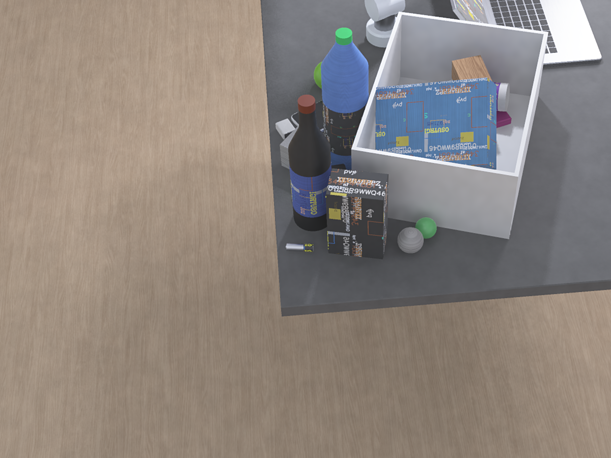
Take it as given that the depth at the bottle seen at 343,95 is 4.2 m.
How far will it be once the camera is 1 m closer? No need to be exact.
3.2 m.

